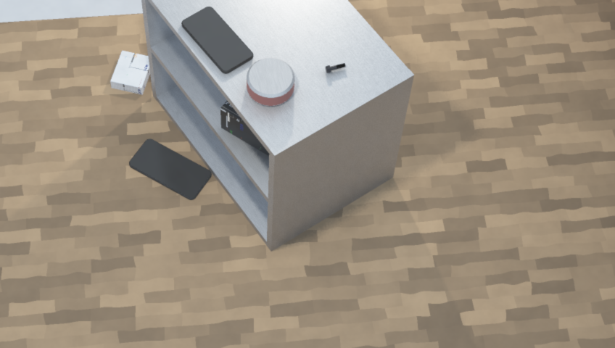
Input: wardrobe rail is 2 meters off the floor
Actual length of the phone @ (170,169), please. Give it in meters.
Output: 0.16
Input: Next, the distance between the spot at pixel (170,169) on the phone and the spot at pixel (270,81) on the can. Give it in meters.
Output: 0.45
